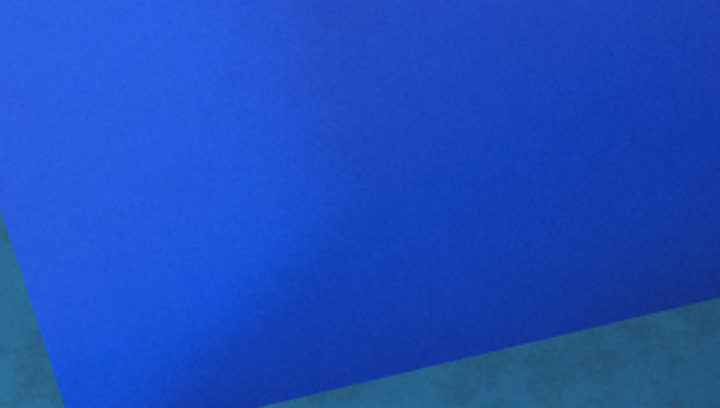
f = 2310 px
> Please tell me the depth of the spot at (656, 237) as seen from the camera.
23.3 inches.
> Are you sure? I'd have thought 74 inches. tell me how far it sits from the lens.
23.3 inches.
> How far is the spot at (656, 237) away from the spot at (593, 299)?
1.1 inches.
